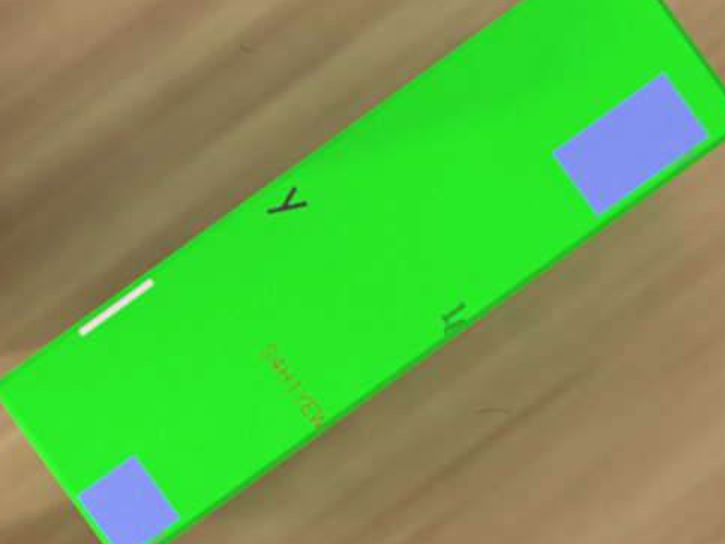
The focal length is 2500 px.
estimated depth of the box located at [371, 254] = 28 centimetres
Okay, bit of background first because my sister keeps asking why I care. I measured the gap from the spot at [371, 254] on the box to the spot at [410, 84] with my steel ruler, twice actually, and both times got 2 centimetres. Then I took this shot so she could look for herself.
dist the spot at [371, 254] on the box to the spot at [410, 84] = 2 centimetres
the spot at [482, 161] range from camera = 29 centimetres
